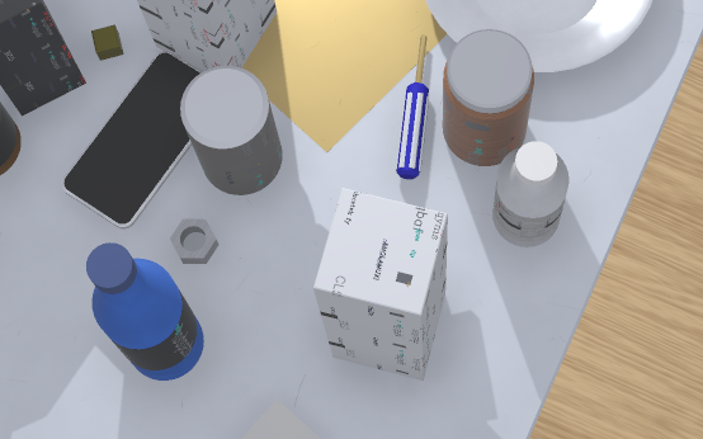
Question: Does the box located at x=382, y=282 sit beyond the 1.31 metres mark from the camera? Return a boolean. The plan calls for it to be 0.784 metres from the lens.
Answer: false

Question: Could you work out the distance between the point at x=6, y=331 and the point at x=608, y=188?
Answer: The distance is about 0.489 metres.

